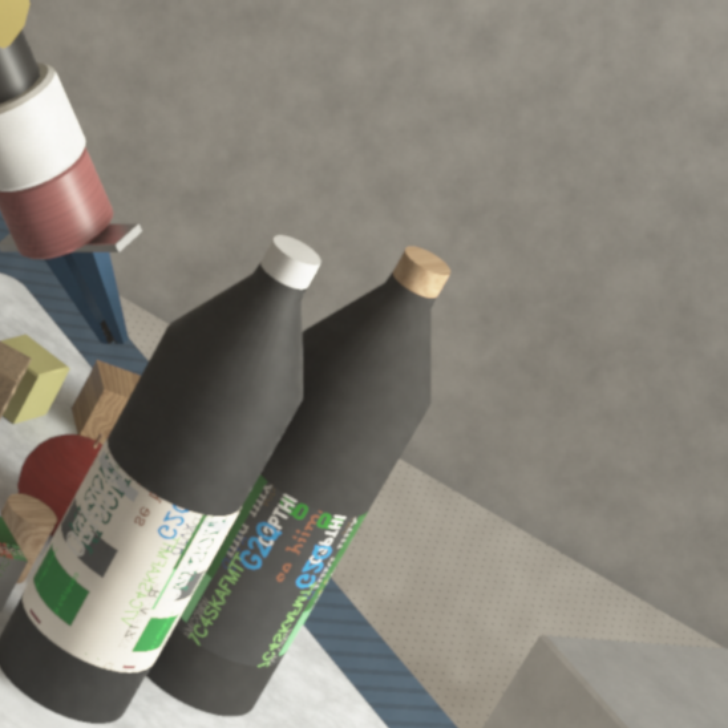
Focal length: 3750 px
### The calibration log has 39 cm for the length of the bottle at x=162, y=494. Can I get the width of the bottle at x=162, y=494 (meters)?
0.11 m

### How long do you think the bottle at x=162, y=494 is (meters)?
According to the information above, 0.39 m.

